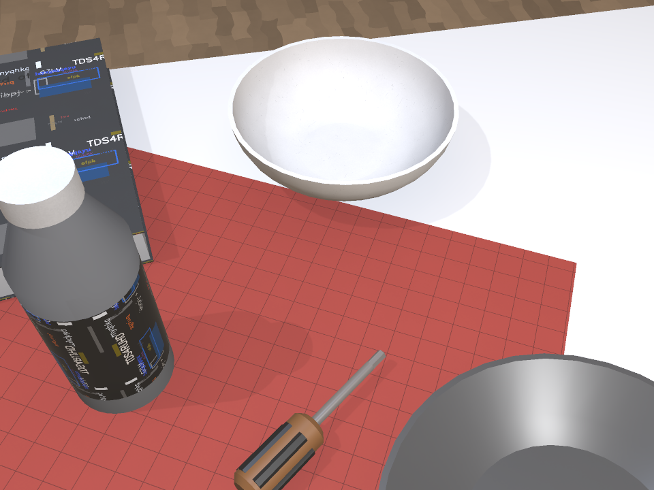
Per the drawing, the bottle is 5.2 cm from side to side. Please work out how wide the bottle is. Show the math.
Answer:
True size: about 5.2 cm (as stated)
Answer: 5.2 cm
